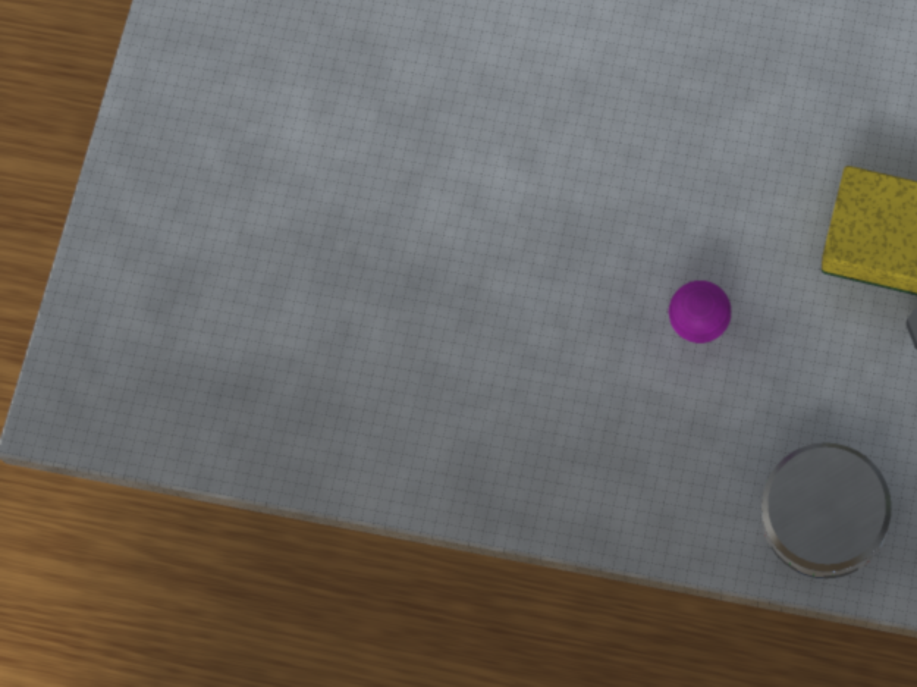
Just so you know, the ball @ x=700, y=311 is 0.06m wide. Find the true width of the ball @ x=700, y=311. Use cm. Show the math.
Physical span = 6.0 cm (your figure)
Answer: 6.0 cm
